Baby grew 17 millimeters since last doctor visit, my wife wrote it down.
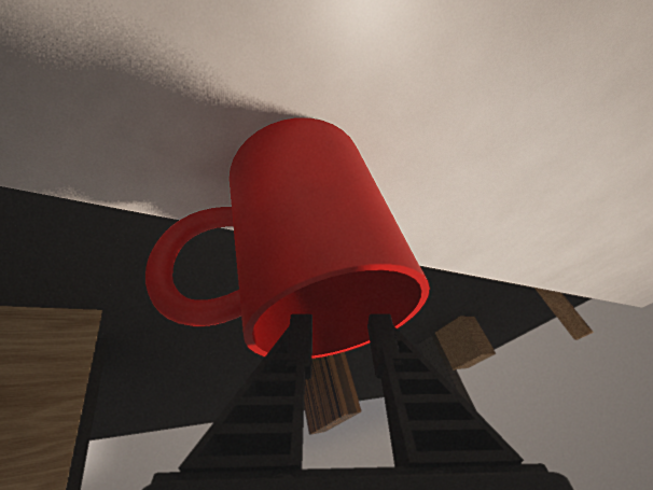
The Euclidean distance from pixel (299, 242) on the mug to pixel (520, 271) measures 344 millimeters.
